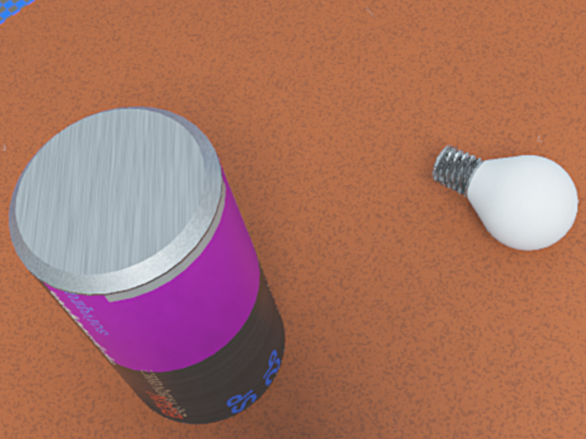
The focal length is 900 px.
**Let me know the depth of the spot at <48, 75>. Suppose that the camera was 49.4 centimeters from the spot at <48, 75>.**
49.4 centimeters.

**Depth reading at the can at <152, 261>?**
26.7 centimeters.

